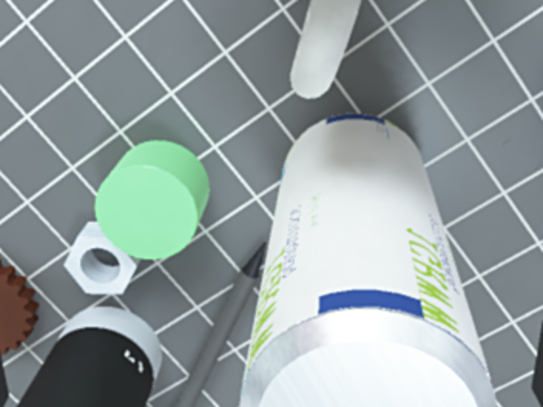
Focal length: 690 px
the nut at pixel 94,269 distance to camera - 0.28m.
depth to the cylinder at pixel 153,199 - 0.25m.
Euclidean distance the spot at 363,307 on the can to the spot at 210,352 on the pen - 0.17m.
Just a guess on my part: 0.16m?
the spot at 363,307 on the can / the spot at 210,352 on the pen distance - 0.17m.
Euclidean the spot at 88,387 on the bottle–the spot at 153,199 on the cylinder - 0.07m.
